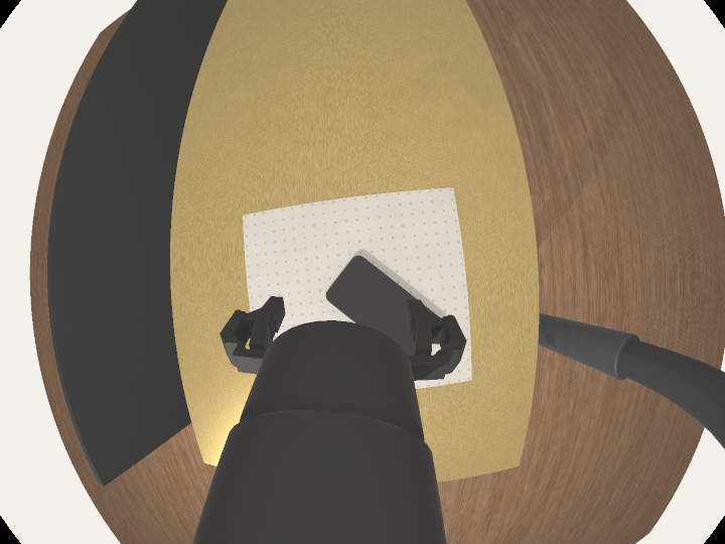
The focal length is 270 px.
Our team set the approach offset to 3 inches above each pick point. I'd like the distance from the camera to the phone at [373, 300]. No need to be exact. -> approx. 14 inches
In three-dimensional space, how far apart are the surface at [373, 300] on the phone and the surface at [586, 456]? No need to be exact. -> approx. 90 inches
